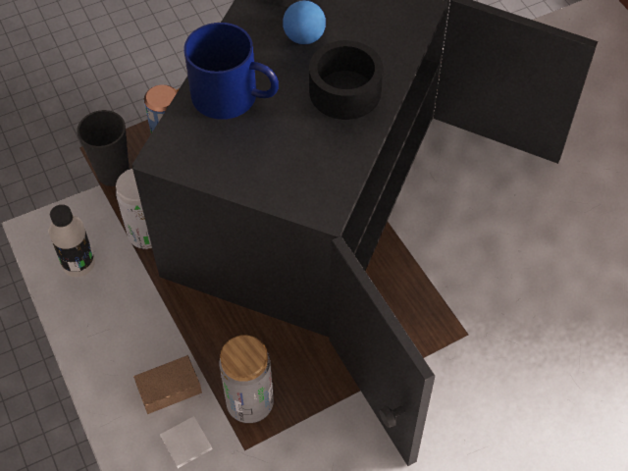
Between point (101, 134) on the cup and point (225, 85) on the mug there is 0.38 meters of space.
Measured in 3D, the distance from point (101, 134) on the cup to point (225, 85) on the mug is 0.38 meters.
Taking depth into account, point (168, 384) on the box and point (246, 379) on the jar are 0.168 meters apart.
